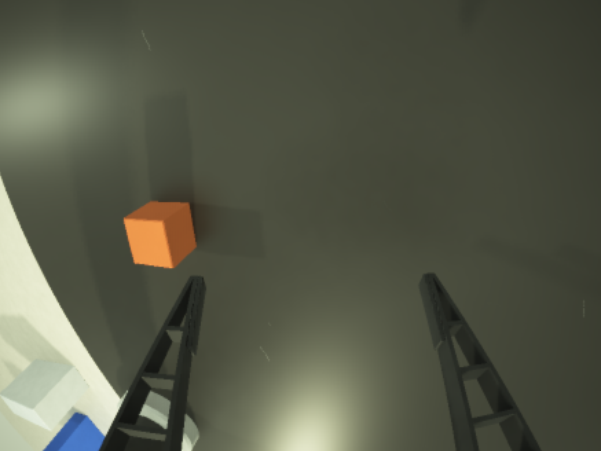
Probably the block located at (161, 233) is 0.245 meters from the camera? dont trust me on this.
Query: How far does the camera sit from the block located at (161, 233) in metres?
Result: approx. 0.183 meters
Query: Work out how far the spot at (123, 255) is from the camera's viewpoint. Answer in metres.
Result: approx. 0.237 meters
